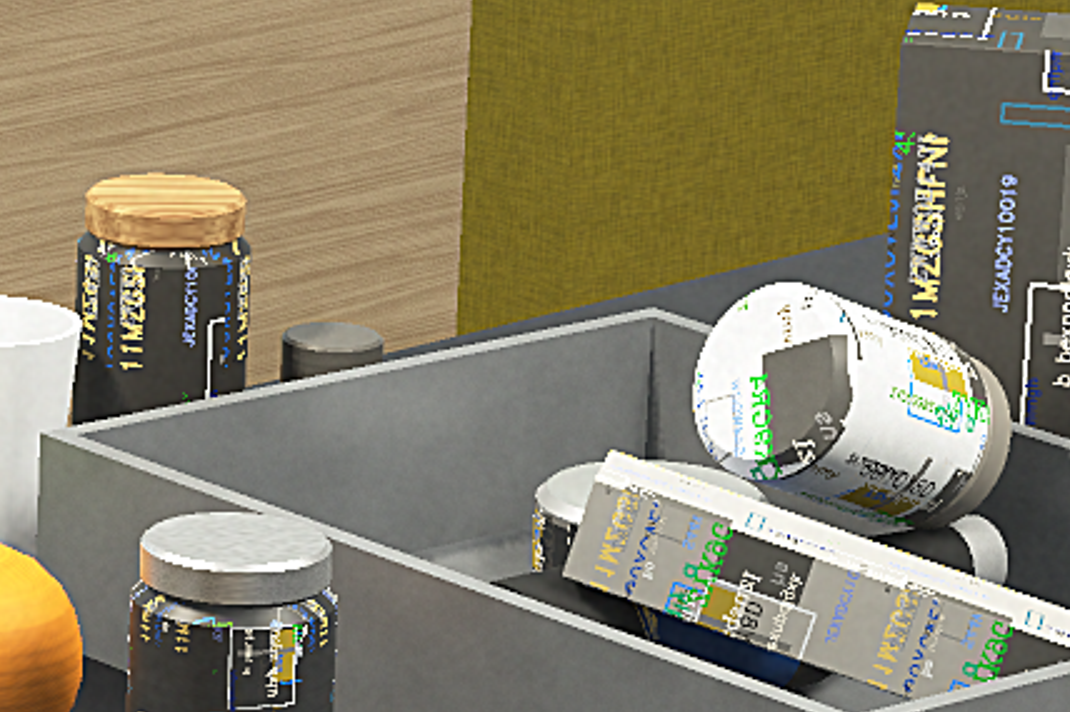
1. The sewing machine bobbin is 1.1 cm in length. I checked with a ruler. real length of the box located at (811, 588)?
16 cm
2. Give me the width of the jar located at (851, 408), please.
7 cm
